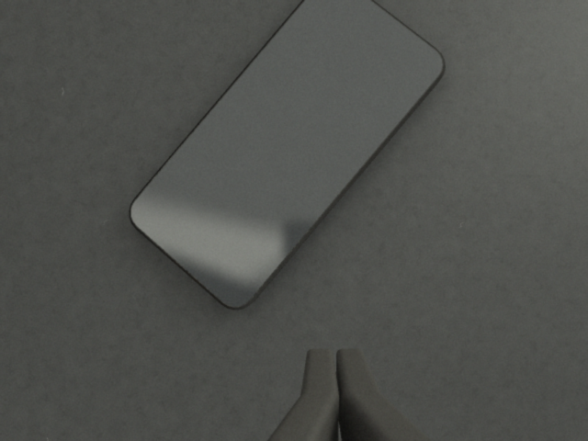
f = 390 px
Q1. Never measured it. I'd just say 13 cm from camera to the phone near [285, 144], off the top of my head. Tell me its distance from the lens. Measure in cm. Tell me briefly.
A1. Around 18 cm.

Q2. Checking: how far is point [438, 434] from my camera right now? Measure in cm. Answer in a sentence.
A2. That's 18 cm.

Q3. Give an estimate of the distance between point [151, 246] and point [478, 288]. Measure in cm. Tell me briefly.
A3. About 16 cm.

